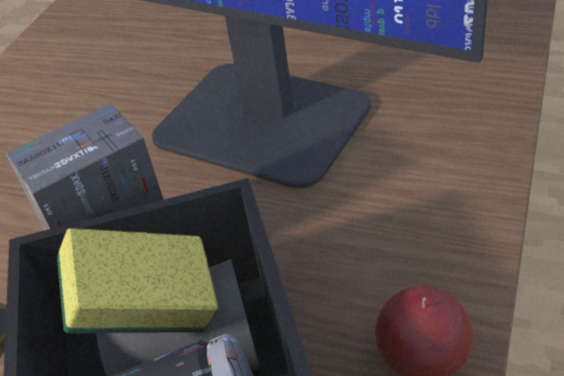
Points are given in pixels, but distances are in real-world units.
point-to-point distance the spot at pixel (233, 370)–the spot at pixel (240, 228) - 187 millimetres
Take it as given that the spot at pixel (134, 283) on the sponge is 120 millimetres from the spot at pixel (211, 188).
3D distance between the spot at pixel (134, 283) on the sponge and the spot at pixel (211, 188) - 120 millimetres
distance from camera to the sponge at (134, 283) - 498 millimetres
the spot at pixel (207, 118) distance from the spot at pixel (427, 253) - 311 millimetres
